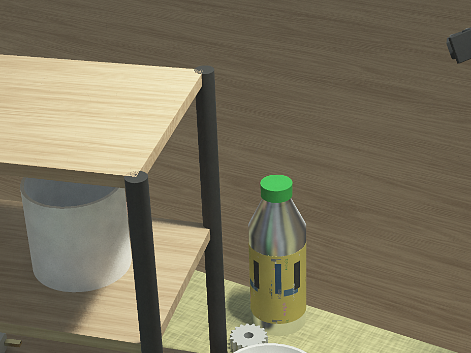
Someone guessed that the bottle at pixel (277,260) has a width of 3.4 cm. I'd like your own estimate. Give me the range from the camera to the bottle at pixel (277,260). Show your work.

Actual span: about 5.4 cm
Endpoints: (249, 255), (306, 255)
Apparent span = 306 - 249 = 57 px
Focal length: about 1140 px
Depth = focal length * actual span / apparent span = 1140 * 5.4 / 57 = 108.0 cm
